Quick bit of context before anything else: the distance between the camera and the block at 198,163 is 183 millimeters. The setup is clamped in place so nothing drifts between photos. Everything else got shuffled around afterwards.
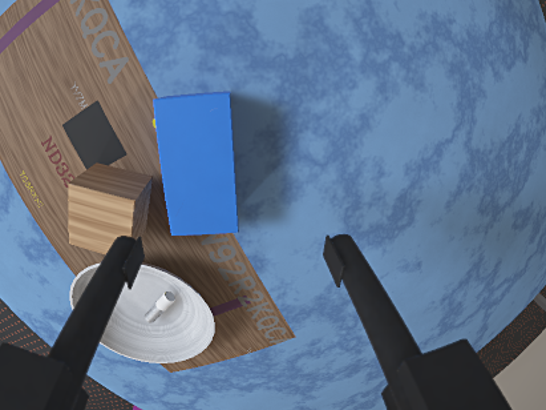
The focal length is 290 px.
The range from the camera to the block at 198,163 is 183 millimeters.
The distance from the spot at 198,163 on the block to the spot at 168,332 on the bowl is 214 millimeters.
